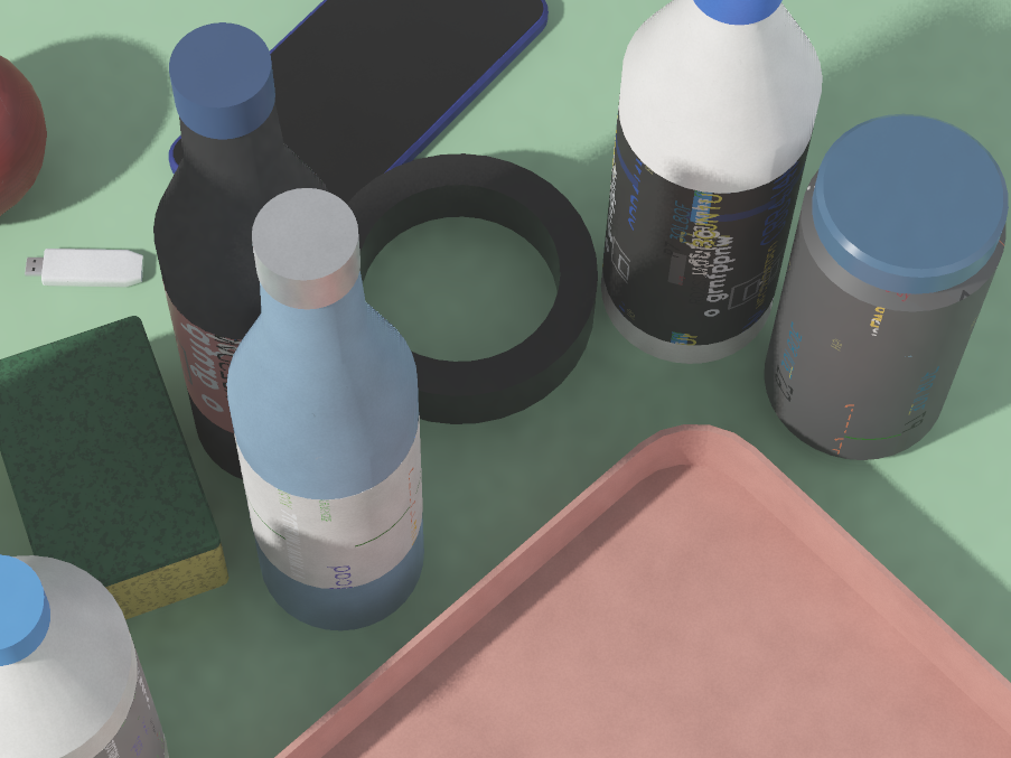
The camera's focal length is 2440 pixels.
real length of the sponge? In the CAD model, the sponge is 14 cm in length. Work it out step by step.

True size ≈ 14.0 cm, as given
No estimate is needed, so the answer is 14.0 cm.
